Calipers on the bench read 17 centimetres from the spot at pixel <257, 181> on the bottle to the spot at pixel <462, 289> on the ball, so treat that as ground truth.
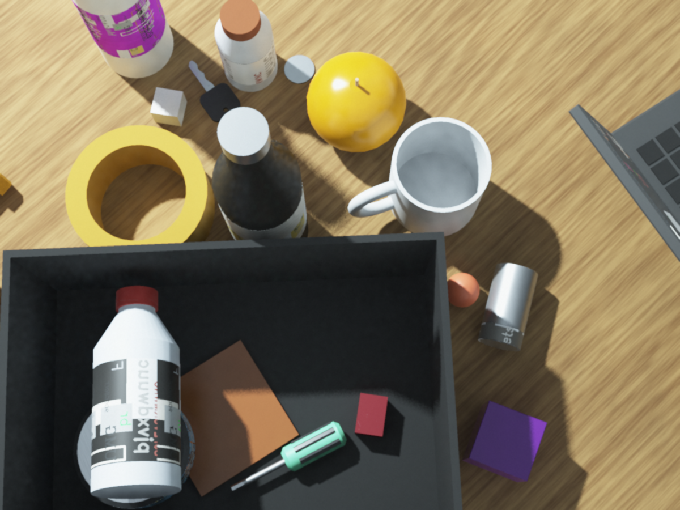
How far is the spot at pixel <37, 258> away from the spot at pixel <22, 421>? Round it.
It comes to 9 centimetres.
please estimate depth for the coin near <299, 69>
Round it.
The camera is 68 centimetres from the coin near <299, 69>.
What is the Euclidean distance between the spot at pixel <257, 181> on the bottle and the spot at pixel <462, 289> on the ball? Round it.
It comes to 17 centimetres.
